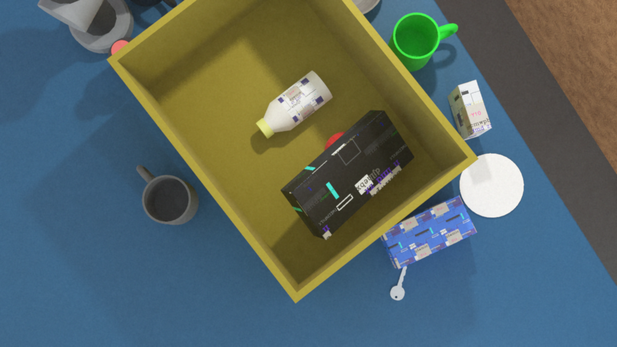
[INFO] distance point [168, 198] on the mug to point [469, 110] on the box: 474 mm.
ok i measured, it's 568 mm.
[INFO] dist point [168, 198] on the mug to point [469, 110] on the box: 568 mm.
